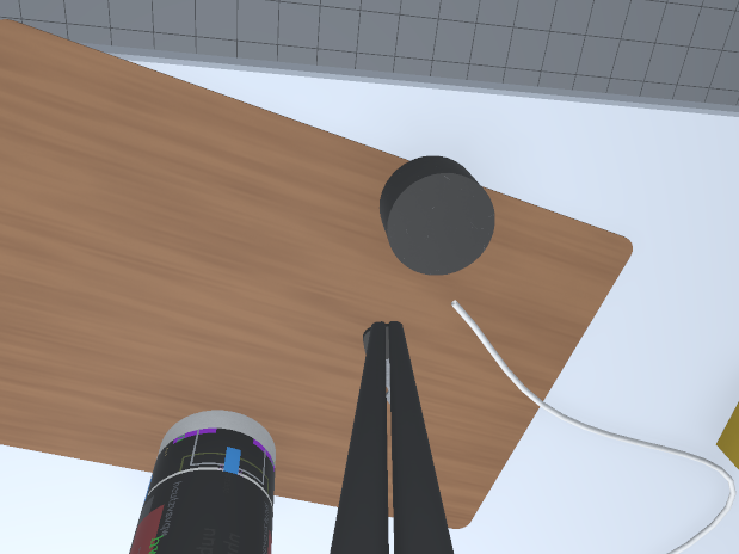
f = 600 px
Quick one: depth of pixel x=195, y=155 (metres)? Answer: 0.271
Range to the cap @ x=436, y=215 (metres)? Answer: 0.266
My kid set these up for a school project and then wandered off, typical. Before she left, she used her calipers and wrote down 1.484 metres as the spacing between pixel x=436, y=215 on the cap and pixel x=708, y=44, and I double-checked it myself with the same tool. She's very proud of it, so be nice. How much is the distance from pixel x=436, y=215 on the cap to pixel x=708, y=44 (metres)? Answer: 1.484
